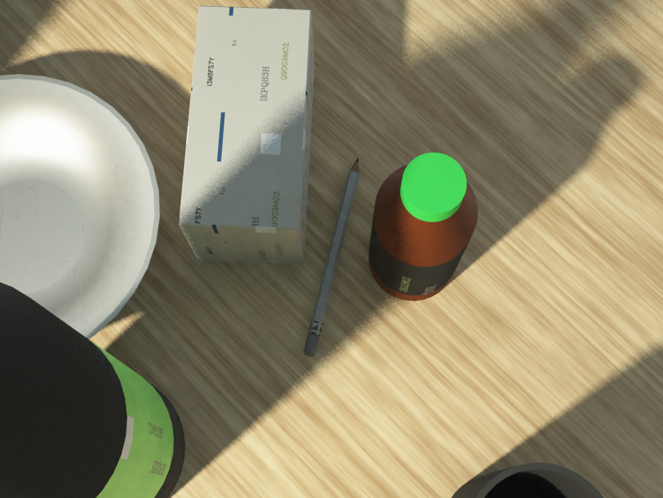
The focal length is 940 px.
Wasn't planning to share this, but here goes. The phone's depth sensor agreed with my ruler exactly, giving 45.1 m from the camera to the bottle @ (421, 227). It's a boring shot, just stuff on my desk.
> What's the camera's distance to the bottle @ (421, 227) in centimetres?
Roughly 45.1 centimetres. The 45.1 m figure must have the wrong number or unit.
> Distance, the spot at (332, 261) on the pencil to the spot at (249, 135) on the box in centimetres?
Approx. 9.5 centimetres.
